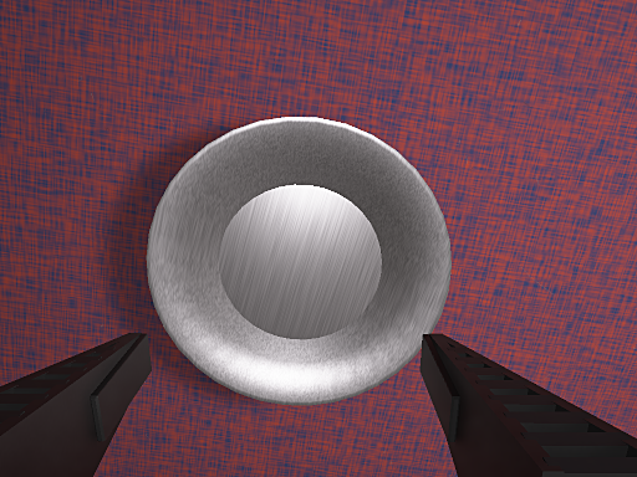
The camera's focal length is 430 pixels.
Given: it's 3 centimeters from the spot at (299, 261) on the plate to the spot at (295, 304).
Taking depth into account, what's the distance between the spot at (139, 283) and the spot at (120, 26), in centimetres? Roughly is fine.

15 centimeters.

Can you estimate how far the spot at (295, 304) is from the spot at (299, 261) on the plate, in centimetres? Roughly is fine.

3 centimeters.

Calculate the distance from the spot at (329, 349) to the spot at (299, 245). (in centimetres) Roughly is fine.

7 centimeters.

